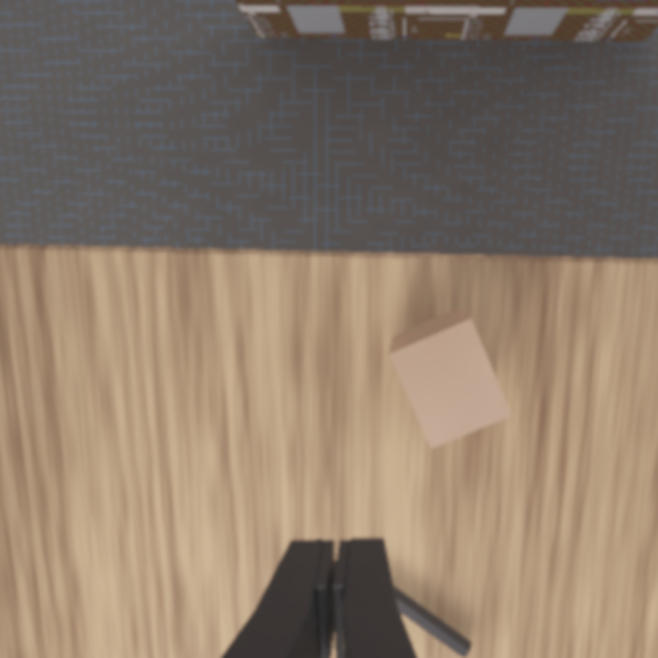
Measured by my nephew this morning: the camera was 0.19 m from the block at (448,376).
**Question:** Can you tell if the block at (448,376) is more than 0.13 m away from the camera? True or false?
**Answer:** True.

